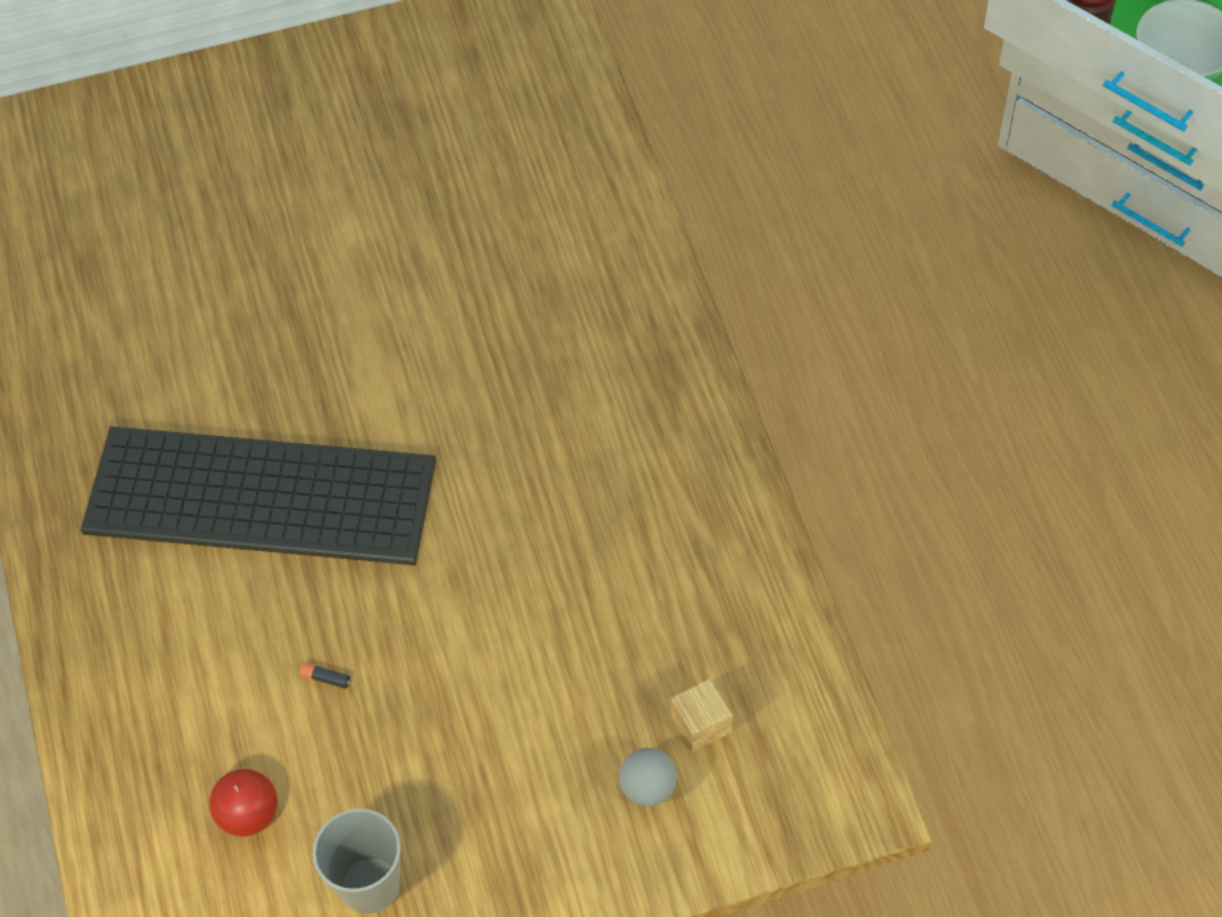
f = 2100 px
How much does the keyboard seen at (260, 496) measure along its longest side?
About 36 cm.

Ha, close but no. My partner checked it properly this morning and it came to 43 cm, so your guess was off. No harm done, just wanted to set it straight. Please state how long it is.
It's 43 cm.

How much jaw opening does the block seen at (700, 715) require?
6 cm wide.

